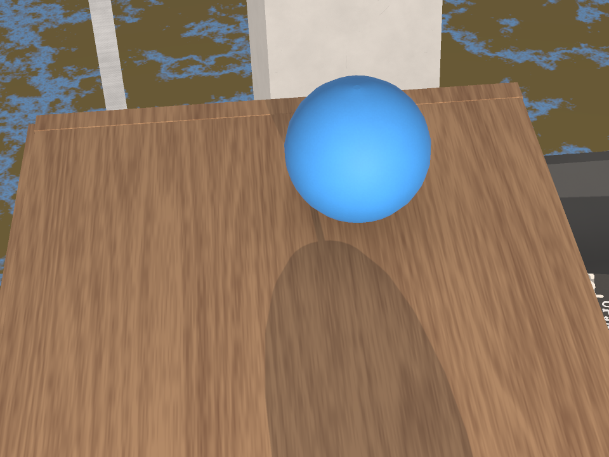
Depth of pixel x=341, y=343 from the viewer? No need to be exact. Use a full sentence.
The camera sees pixel x=341, y=343 at a depth of 52 centimeters.
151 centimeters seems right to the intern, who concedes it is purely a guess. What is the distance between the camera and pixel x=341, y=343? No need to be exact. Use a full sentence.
In camera coordinates, pixel x=341, y=343 has a depth of 52 centimeters.
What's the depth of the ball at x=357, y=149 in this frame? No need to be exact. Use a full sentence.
The depth of the ball at x=357, y=149 is 54 centimeters.
